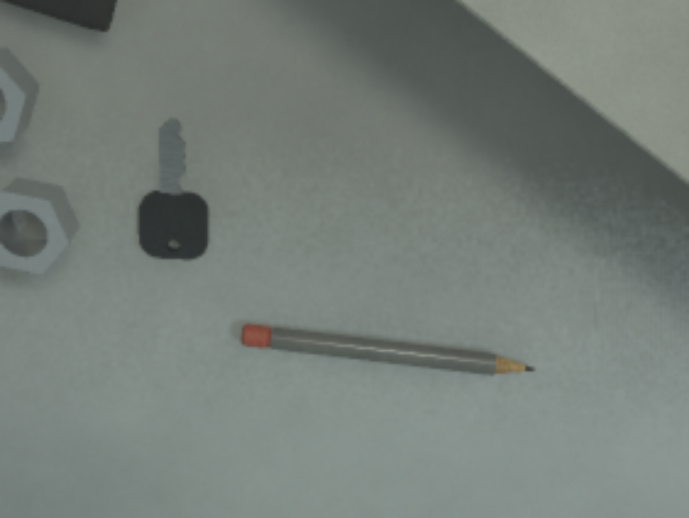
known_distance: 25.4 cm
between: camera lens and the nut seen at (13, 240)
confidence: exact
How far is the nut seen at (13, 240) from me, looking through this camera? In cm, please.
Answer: 25.4 cm.
